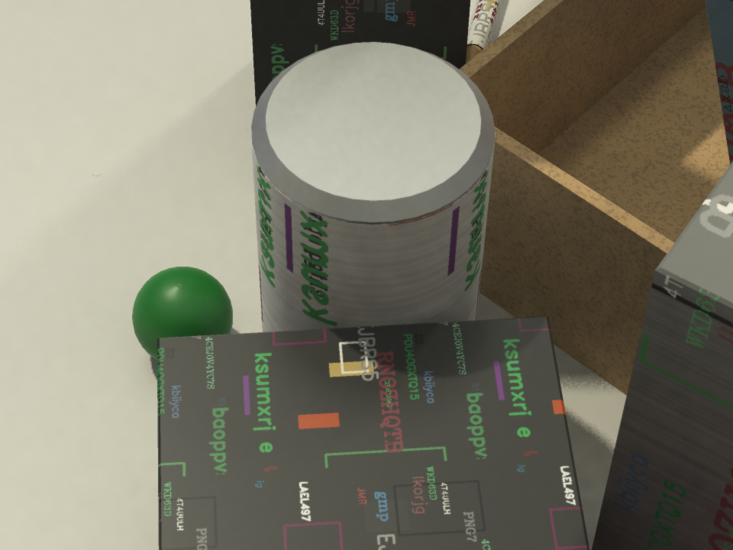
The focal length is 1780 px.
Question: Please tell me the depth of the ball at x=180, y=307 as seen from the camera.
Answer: Approximately 55.2 centimetres.

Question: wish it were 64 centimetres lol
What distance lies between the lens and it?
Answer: Somewhere near 55.2 centimetres.

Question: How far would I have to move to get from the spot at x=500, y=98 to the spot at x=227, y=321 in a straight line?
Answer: roughly 11.5 centimetres

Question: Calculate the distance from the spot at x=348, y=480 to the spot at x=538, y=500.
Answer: That's roughly 5 centimetres.

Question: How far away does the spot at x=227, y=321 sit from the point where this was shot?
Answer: 56.3 centimetres, roughly.

